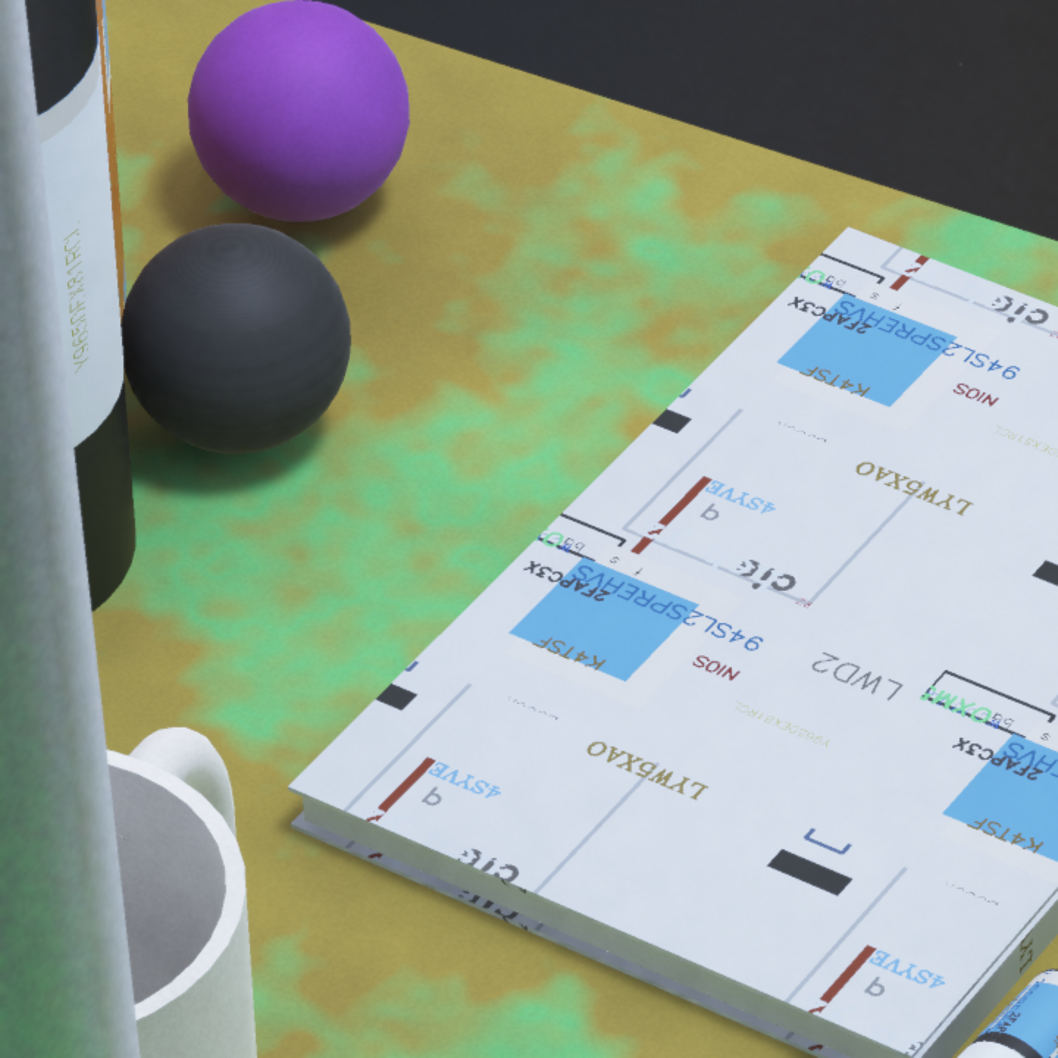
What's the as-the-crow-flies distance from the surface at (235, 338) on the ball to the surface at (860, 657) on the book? About 0.13 metres
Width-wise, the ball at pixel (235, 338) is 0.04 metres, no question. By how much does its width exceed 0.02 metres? 0.02 metres
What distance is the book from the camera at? About 1.24 metres
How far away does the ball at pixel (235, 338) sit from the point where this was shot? About 1.27 metres
